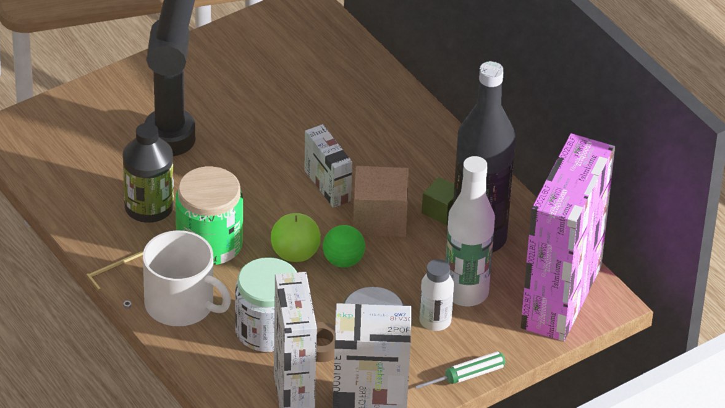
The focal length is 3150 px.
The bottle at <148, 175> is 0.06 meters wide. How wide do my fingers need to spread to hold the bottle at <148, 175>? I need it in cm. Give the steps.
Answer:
True size ≈ 6.0 cm (as stated)
No estimate is needed, so the answer is 6.0 cm.
